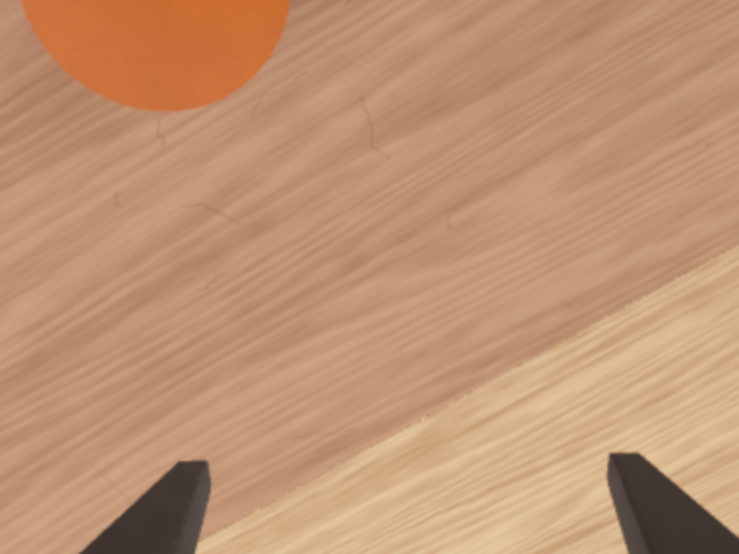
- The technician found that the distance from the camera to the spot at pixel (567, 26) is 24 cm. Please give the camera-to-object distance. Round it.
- 24 cm
